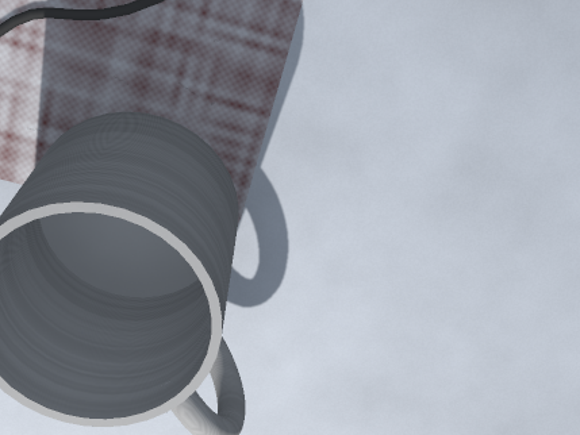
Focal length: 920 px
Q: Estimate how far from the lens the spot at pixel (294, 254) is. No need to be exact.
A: 35 centimetres
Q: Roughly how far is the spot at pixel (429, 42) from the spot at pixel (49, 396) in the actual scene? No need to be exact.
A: 17 centimetres
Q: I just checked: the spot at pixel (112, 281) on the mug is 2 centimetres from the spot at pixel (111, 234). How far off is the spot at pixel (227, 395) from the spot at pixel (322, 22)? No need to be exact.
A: 14 centimetres
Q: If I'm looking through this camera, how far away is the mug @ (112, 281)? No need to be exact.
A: 36 centimetres
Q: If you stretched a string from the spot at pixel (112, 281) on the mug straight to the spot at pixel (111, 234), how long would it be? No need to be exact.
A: 2 centimetres
